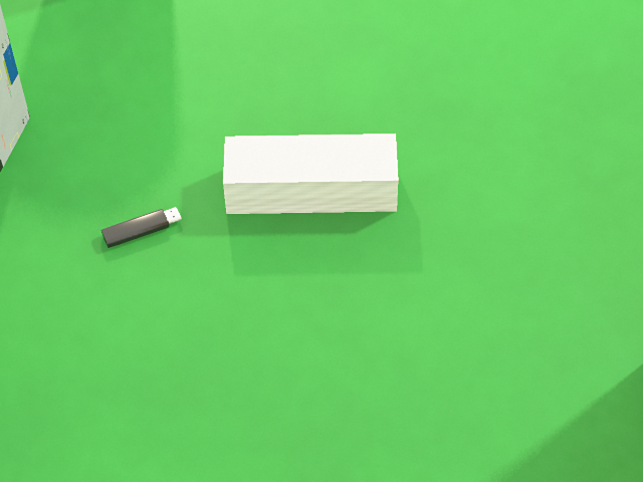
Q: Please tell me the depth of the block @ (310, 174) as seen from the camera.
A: ~703 mm
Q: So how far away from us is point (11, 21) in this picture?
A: ~808 mm
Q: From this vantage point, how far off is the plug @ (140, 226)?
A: ~708 mm
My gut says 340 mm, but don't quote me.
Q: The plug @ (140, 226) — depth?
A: ~708 mm
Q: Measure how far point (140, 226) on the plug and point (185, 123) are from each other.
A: ~78 mm
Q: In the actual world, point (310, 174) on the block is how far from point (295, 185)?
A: ~9 mm
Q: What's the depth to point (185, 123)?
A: ~758 mm
